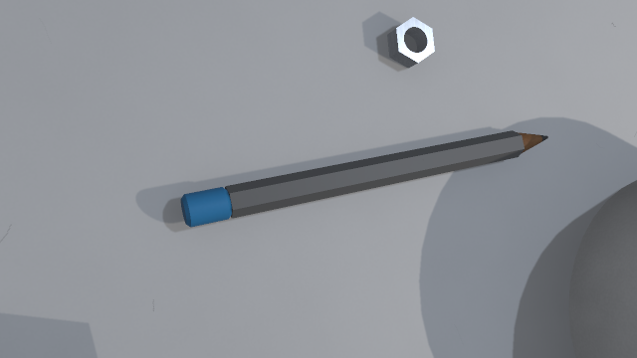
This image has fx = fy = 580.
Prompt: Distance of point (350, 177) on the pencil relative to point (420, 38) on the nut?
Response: About 5.4 cm.

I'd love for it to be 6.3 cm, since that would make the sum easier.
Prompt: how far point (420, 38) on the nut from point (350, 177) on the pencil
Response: About 5.4 cm.

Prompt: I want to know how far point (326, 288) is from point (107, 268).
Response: About 6.2 cm.

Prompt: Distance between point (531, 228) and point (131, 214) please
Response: About 13.1 cm.

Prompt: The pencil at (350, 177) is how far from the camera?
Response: About 16.9 cm.

